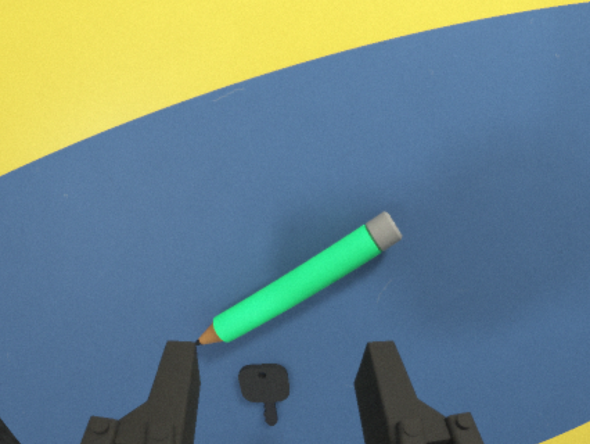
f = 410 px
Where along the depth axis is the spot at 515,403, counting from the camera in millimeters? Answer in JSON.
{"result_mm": 196}
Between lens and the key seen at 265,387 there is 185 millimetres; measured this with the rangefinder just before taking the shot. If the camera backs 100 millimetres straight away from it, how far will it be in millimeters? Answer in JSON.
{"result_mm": 285}
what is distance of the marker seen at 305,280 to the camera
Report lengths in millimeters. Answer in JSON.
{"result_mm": 153}
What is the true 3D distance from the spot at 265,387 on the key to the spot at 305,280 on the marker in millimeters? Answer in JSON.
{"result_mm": 68}
